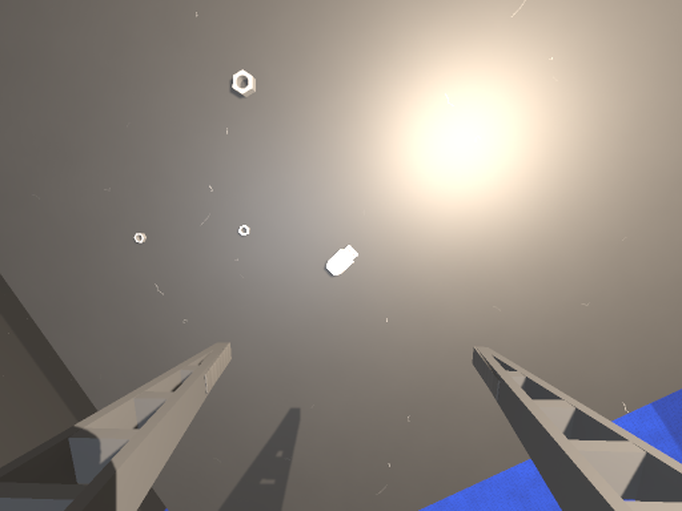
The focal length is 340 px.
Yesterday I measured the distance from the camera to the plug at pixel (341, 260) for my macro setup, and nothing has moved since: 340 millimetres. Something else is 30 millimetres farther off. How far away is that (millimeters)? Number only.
370
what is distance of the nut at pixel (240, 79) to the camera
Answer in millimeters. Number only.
328
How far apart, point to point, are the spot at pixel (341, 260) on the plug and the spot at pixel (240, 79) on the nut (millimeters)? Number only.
201
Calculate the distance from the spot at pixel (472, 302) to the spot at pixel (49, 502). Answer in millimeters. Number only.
336
